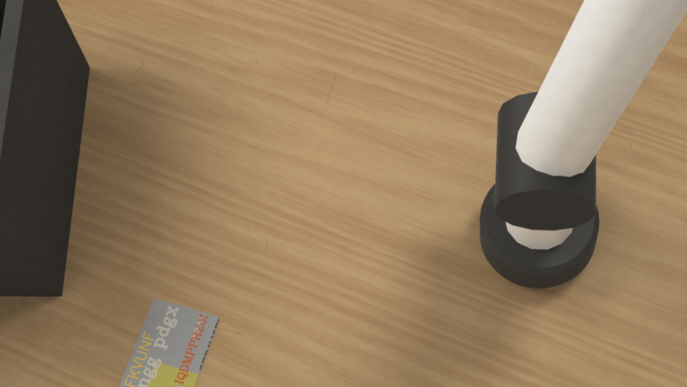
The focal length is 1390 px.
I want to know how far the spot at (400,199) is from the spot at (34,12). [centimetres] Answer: 30.7 cm
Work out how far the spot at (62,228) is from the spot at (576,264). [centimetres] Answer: 38.8 cm
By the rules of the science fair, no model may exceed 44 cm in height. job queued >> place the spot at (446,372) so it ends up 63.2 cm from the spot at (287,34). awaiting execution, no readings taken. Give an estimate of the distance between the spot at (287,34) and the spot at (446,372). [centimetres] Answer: 31.6 cm
